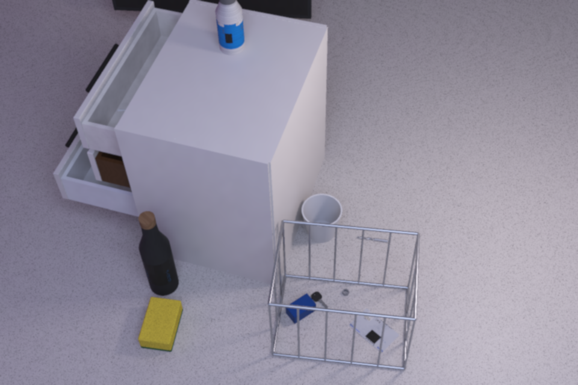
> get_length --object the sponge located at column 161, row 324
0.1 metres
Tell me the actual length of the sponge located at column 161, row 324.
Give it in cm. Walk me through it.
True span ≈ 10.0 cm (as stated)
No estimate is needed, so the answer is 10.0 cm.
